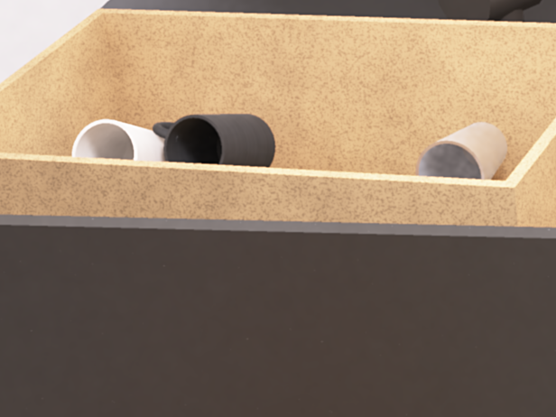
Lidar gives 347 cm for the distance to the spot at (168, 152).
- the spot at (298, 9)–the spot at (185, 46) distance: 88 cm
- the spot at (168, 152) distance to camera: 347 cm
